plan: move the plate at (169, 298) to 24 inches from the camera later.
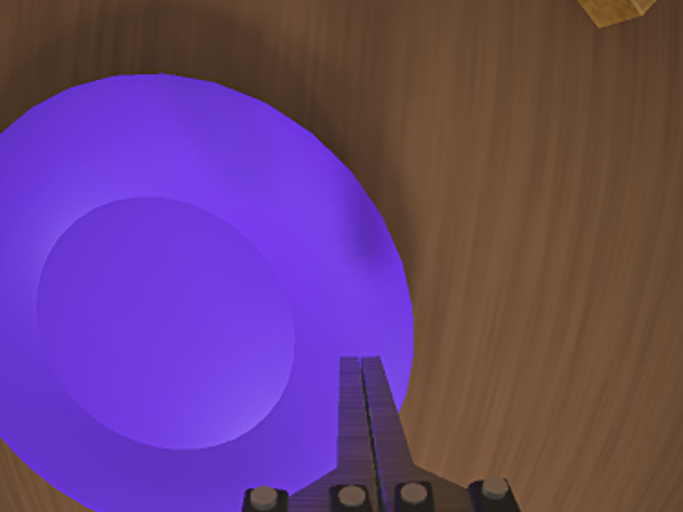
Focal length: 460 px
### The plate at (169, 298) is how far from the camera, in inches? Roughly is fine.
~6 inches

